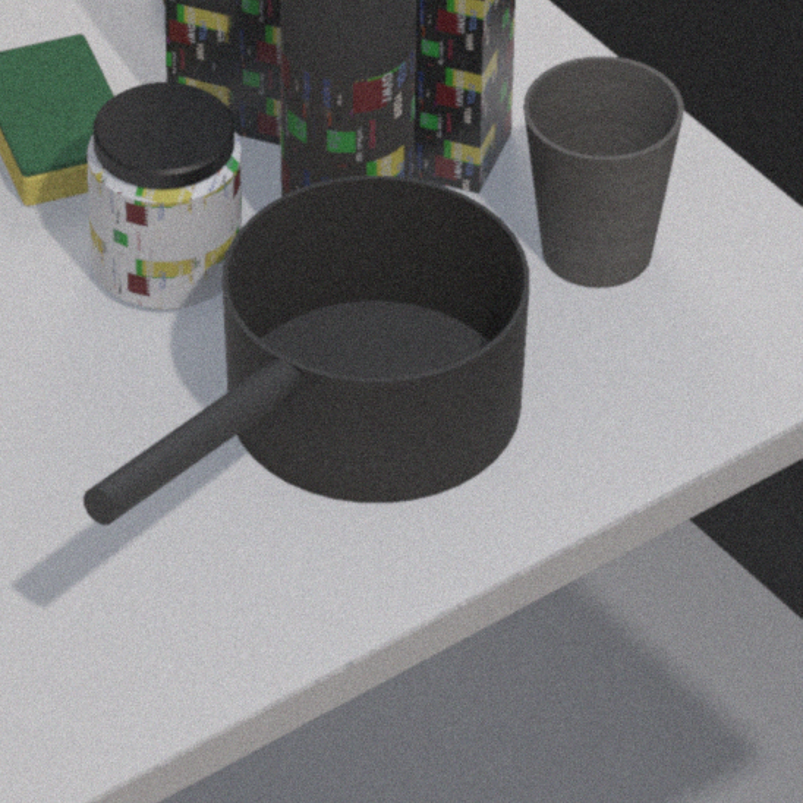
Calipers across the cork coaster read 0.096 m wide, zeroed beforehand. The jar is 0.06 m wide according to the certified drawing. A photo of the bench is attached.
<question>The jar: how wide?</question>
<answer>0.06 m</answer>
